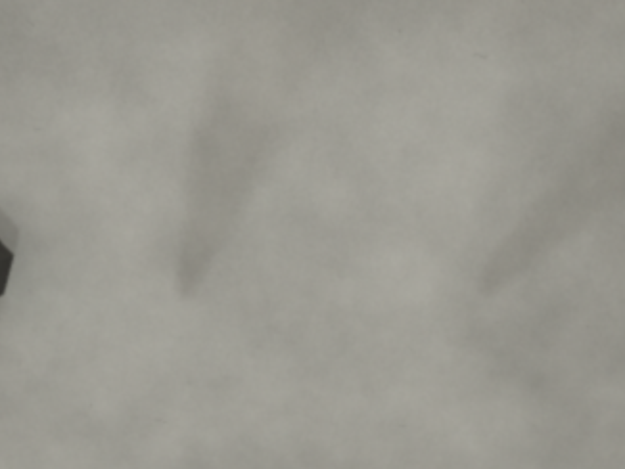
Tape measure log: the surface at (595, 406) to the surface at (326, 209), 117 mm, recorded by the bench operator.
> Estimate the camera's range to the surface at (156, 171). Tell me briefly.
Depth: 168 mm.
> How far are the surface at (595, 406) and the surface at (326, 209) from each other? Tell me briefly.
117 mm
